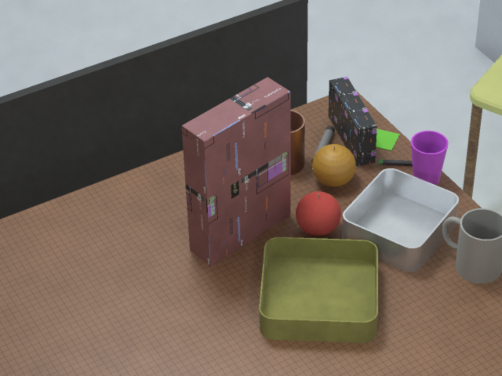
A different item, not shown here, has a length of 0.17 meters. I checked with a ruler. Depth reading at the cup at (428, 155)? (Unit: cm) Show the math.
Actual span ≈ 9.3 cm
Edges: (420, 179), (432, 131)
Span in the image = √((432 − 420)² + (179 − 131)²) = 49 px
Focal length ≈ 1370 px
Distance from the camera = focal length × actual span ÷ span in the image = 1370 × 9.3 ÷ 49 = 260.0 cm
